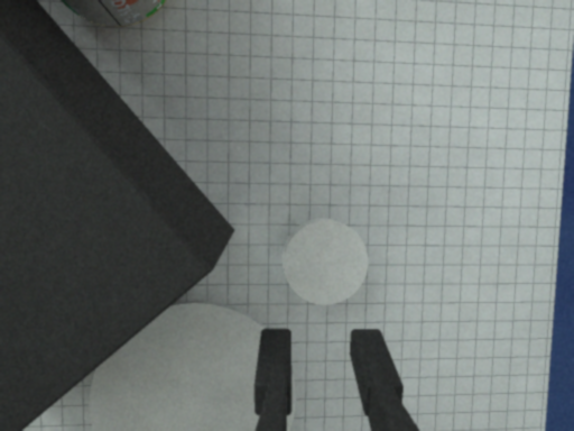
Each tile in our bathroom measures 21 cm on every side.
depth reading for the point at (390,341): 18 cm
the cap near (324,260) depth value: 16 cm
